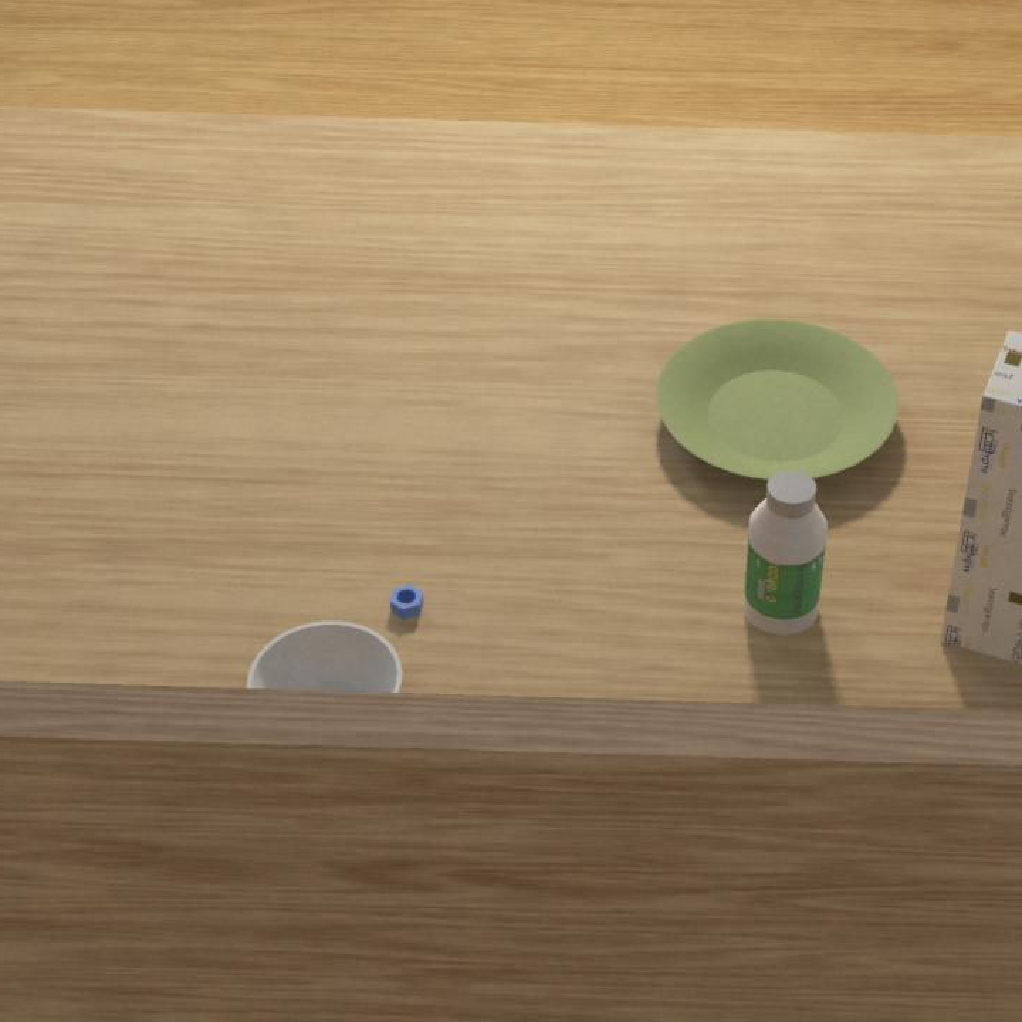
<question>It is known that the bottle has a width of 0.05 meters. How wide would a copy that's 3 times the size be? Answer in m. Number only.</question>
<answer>0.15</answer>
